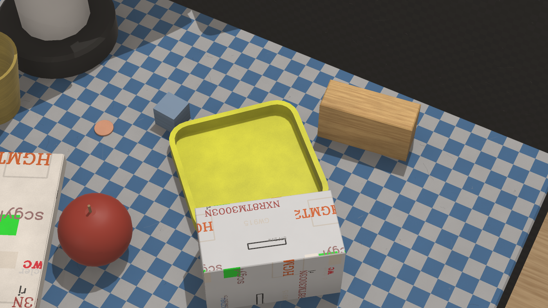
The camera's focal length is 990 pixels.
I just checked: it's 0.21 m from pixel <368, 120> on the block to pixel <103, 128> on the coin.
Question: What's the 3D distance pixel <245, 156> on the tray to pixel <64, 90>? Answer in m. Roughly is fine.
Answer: Approx. 0.16 m.

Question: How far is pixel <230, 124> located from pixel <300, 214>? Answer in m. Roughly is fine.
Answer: Approx. 0.14 m.

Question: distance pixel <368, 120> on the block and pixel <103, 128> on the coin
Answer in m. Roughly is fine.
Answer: 0.21 m.

